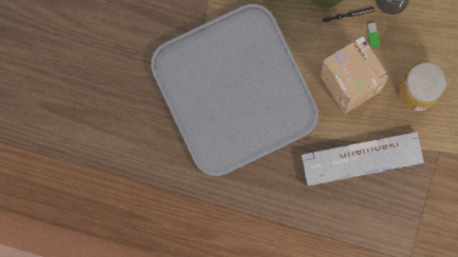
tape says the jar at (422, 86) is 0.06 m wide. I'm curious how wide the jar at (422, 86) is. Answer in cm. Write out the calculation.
True size = 6.0 cm (from the question)
So the width is 6.0 cm.
